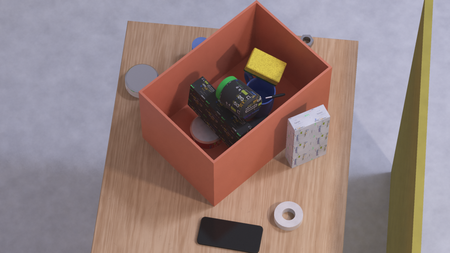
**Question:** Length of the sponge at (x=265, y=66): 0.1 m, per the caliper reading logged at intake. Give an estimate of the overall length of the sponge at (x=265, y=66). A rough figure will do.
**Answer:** Along its longest axis, the sponge at (x=265, y=66) measures 0.1 m.

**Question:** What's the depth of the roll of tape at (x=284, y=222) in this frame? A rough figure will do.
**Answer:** The depth of the roll of tape at (x=284, y=222) is 4.3 m.

